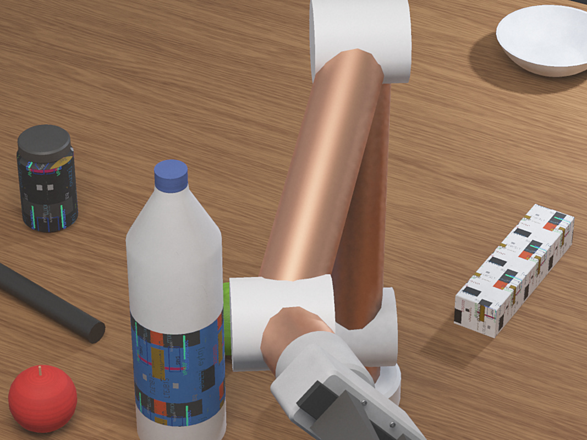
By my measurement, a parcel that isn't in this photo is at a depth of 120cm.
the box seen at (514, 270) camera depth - 219cm
